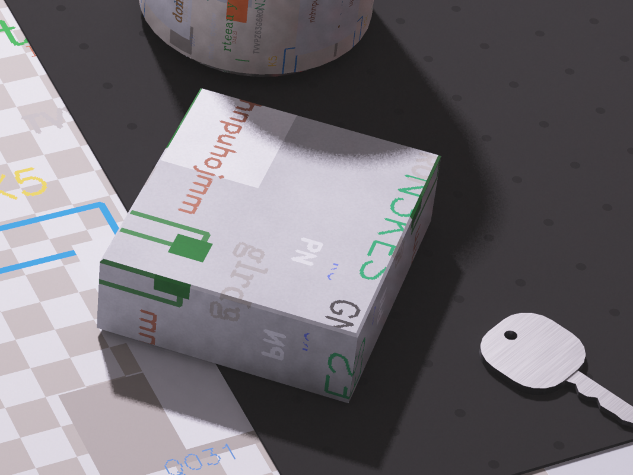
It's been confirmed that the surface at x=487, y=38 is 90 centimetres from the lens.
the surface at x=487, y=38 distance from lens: 90 centimetres.
